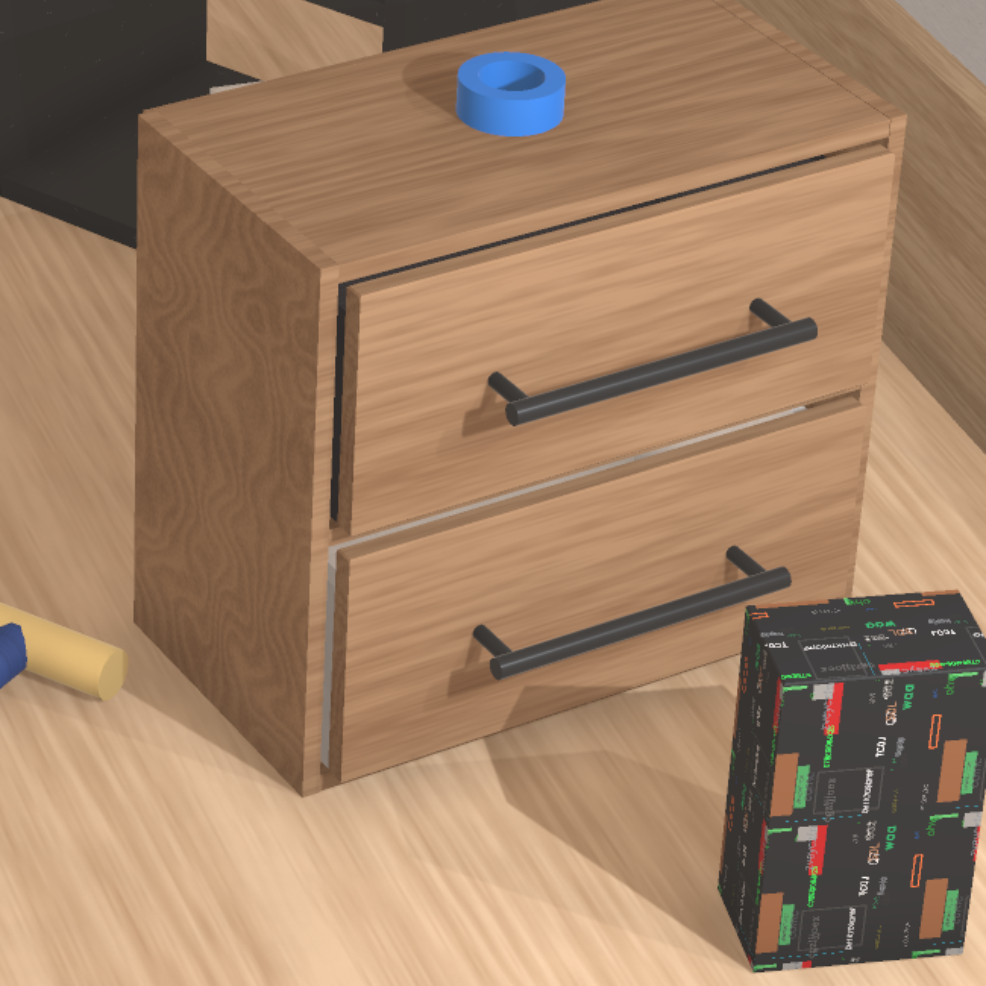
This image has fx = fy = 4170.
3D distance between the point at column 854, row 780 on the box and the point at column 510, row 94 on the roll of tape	0.36 metres.
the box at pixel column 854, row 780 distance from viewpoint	1.84 metres.
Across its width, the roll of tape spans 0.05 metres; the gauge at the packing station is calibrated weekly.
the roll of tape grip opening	0.05 metres.
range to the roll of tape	1.96 metres.
